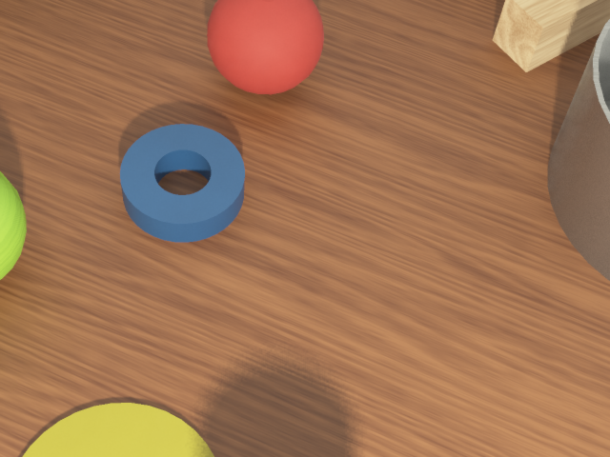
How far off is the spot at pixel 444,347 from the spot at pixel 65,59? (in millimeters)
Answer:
299
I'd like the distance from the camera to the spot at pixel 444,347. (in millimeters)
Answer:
528
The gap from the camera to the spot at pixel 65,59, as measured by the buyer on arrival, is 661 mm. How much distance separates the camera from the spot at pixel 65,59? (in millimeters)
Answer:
661
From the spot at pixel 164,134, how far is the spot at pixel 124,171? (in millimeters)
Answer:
37
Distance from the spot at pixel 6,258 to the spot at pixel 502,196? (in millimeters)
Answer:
305
